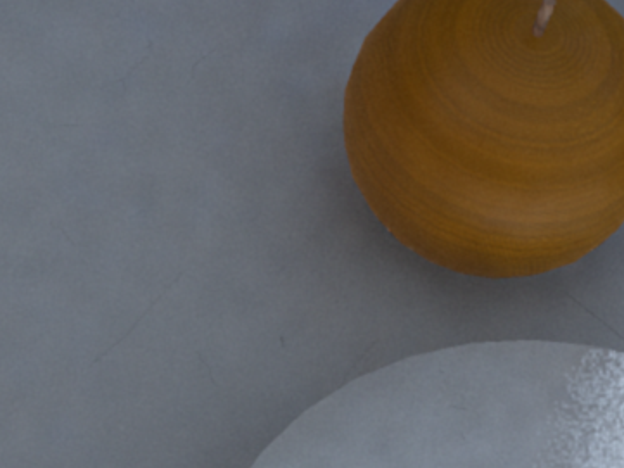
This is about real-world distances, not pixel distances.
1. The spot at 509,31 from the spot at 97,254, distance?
0.1 metres
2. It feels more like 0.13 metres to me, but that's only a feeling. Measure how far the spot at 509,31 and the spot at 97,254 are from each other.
0.1 metres
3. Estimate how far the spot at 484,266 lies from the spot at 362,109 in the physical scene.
0.04 metres
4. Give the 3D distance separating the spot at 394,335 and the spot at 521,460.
0.04 metres
